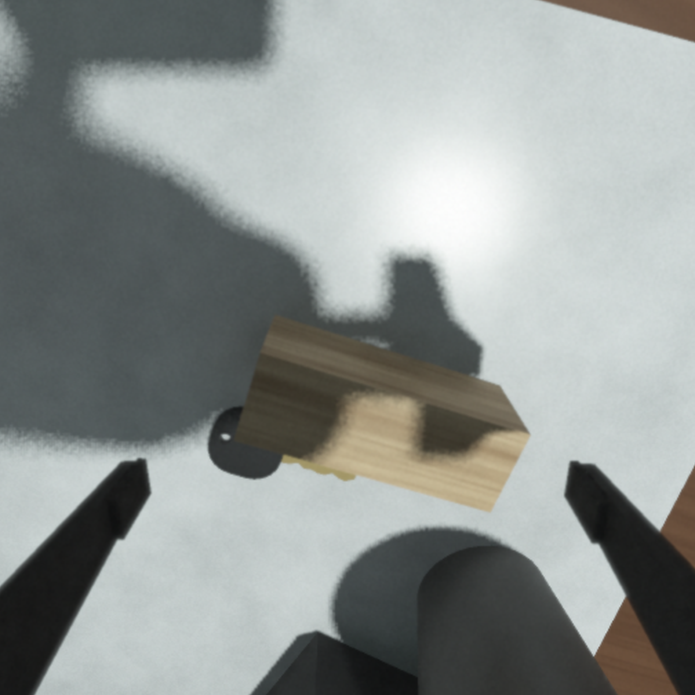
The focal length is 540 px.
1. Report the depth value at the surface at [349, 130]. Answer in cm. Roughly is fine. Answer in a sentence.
It's roughly 15 centimeters from the lens.
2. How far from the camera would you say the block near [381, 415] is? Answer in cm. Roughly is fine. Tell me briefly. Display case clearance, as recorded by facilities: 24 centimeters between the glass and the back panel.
Approximately 15 centimeters.
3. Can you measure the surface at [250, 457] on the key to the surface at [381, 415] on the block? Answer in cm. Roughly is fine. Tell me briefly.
Just about 6 centimeters.
